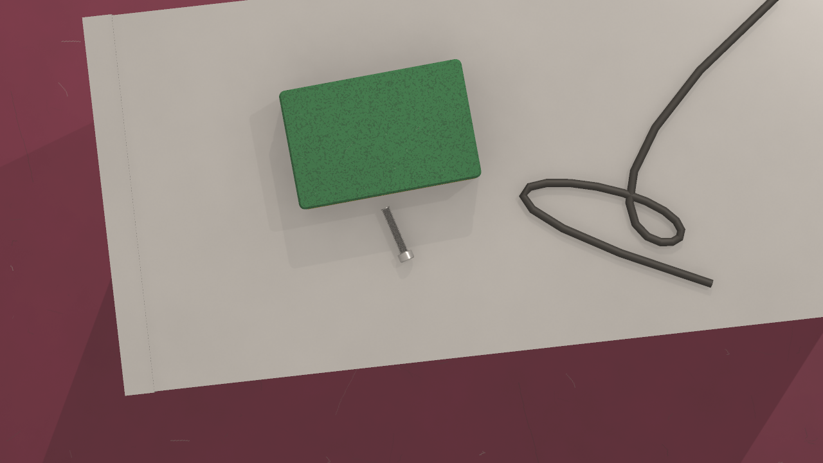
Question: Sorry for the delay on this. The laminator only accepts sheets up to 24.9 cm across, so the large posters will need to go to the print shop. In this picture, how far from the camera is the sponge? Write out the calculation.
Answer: Actual size ~ 6.0 cm
Opposite edges: (369, 75), (391, 193)
Size in pixels = sqrt((391 - 369)**2 + (193 - 75)**2) = 120 px
Focal length ~ 1810 px
Distance = focal length * actual size / size in pixels = 1810 * 6.0 / 120 = 90.5 cm
